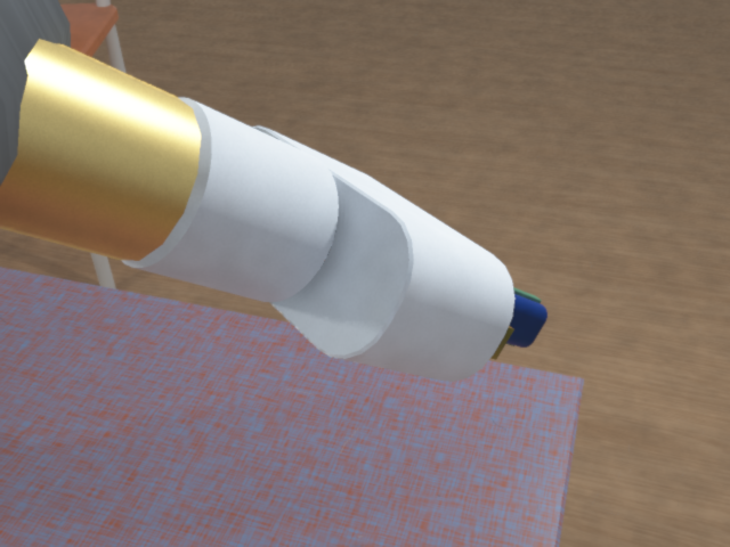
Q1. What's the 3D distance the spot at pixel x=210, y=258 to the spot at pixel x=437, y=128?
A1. 77.7in

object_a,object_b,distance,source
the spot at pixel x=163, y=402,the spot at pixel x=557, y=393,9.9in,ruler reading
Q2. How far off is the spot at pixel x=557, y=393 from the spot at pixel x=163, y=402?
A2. 9.9in

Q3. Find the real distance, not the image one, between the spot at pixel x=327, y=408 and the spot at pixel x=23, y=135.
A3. 13.2in

